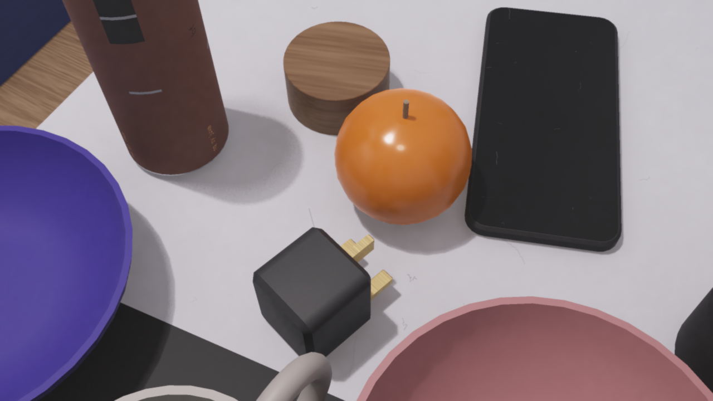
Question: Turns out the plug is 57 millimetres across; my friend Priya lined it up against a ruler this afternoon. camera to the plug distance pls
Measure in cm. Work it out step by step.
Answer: True span ≈ 5.7 cm (from the question)
Endpoints: (273, 328), (374, 242)
Span in the image = sqrt((374 - 273)^2 + (328 - 242)^2) = 133 px
Focal length ≈ 770 px
Distance from the camera = focal length * true span / span in the image = 770 * 5.7 / 133 = 33.0 cm
